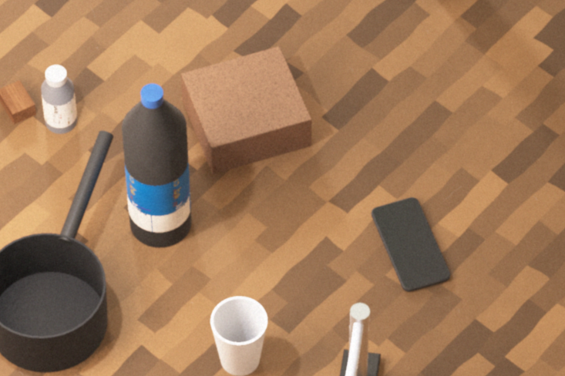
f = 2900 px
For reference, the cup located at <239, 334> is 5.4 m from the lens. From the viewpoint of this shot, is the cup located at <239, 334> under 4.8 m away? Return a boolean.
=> false
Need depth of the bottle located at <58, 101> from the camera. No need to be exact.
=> The camera is 5.6 m from the bottle located at <58, 101>.
